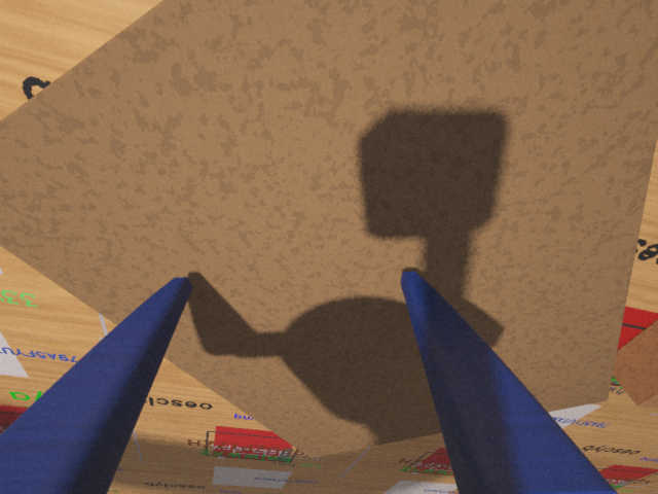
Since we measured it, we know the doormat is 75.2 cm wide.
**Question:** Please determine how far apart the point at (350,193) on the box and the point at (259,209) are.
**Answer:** 2.8 cm

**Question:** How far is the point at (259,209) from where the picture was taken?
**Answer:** 9.1 cm

